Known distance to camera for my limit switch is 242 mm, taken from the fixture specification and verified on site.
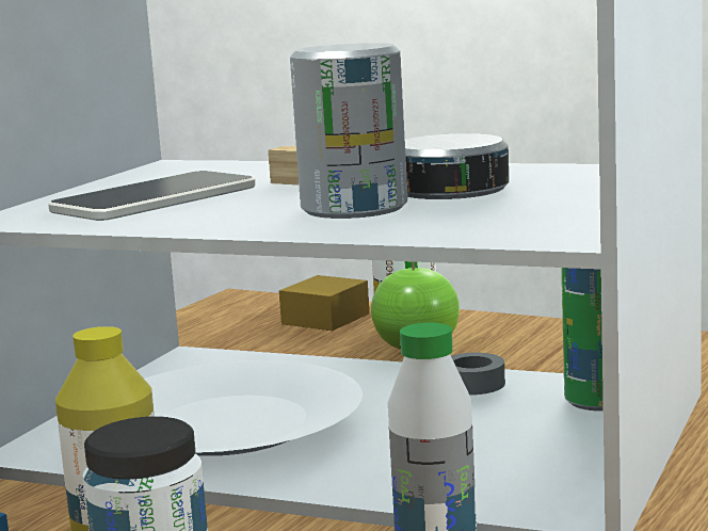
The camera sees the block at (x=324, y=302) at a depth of 1281 mm.
